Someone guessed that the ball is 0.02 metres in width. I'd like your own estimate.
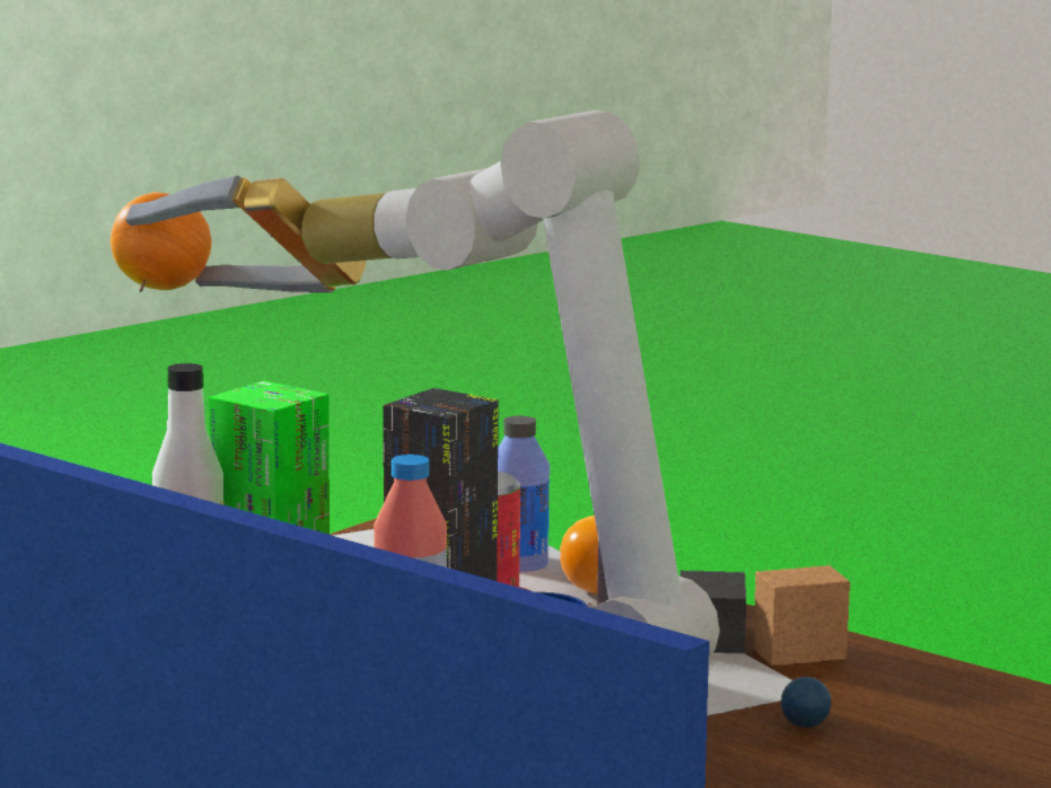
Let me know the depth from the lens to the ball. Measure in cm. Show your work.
Physical size ≈ 3.9 cm
Opposite edges: (781, 701), (830, 701)
Size in the image = 830 − 781 = 49 px
Focal length ≈ 2670 px
Distance from the camera = focal length × physical size / size in the image = 2670 × 3.9 / 49 = 212.5 cm
